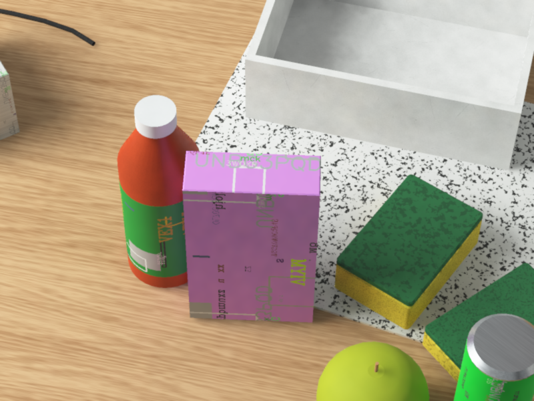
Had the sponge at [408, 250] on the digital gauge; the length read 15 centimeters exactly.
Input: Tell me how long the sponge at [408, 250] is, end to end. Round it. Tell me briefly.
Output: 15 centimeters, going by the figure you gave.
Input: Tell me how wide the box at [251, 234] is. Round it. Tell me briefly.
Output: 13 centimeters
